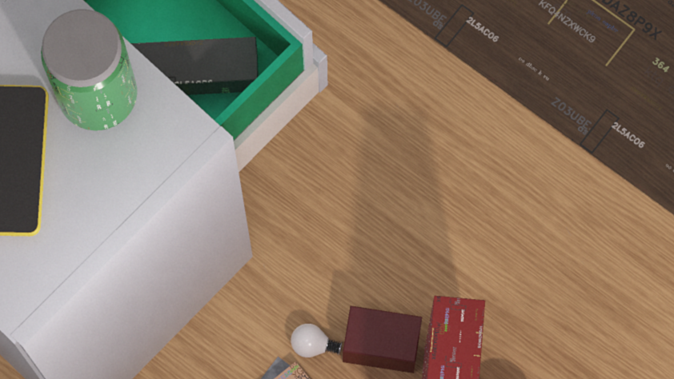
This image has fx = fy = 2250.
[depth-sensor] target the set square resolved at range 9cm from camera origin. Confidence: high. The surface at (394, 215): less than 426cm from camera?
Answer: yep
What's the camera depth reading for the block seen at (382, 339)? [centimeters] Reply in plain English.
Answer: About 256cm from the camera.
